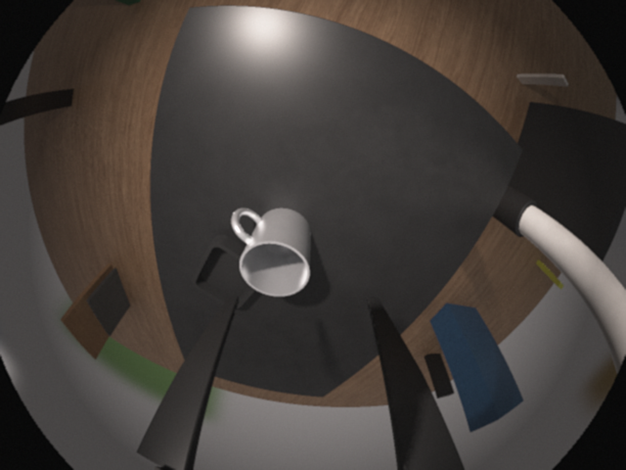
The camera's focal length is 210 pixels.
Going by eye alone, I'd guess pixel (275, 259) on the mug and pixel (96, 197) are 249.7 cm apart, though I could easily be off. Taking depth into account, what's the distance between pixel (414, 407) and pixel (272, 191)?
Around 28.3 cm.
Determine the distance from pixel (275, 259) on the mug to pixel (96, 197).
Around 211.3 cm.
